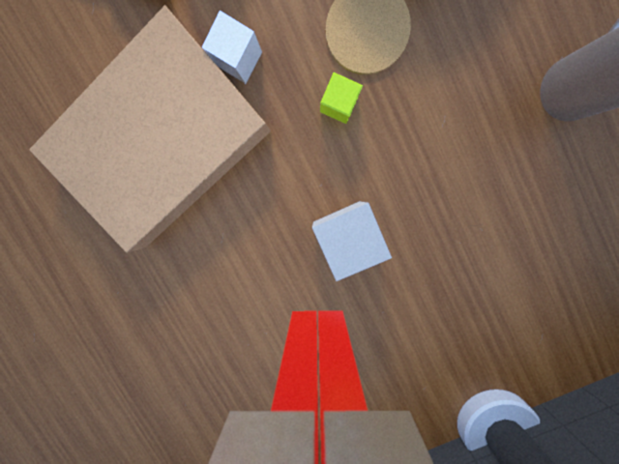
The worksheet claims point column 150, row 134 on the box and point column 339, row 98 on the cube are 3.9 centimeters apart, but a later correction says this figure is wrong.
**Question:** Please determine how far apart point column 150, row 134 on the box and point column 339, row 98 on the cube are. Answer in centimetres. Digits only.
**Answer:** 19.4

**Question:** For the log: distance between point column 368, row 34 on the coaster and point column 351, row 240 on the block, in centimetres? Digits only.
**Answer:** 21.6

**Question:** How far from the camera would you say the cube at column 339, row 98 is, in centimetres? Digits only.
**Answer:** 26.4

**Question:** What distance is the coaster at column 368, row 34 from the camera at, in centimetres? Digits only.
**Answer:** 28.1

